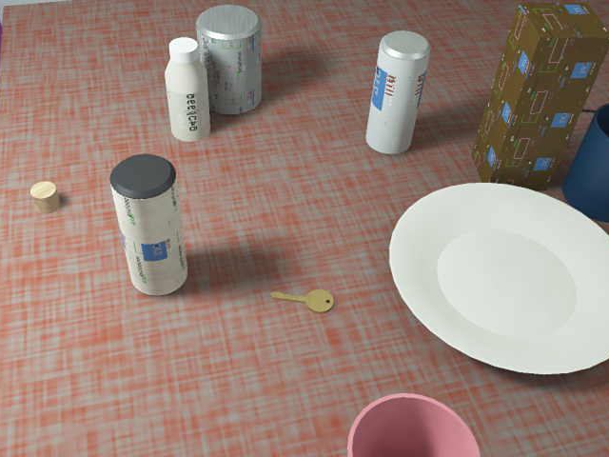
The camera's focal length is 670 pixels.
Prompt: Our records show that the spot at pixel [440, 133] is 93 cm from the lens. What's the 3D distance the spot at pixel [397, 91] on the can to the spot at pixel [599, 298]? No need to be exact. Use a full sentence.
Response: A string stretched from the spot at pixel [397, 91] on the can to the spot at pixel [599, 298] would measure 33 cm.

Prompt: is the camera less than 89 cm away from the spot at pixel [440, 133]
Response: no

